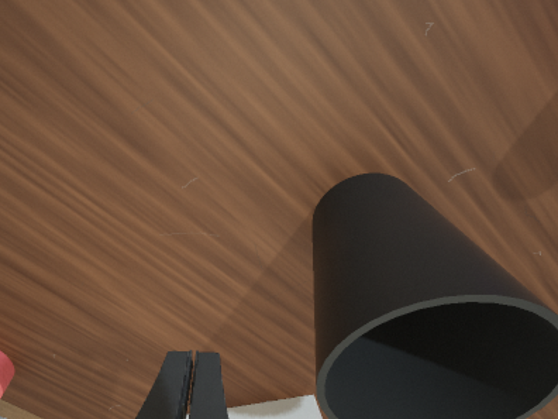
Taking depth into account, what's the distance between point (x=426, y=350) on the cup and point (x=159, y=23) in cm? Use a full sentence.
The segment joining point (x=426, y=350) on the cup and point (x=159, y=23) has a length of 19.5 centimetres.

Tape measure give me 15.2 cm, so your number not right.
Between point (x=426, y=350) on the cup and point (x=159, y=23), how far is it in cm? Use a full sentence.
The direct distance between point (x=426, y=350) on the cup and point (x=159, y=23) works out to 15.2 centimetres.

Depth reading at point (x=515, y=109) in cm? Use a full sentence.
The depth of point (x=515, y=109) is 16.1 centimetres.

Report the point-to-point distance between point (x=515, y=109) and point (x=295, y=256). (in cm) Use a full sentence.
Measured in 3D, the distance from point (x=515, y=109) to point (x=295, y=256) is 10.4 centimetres.

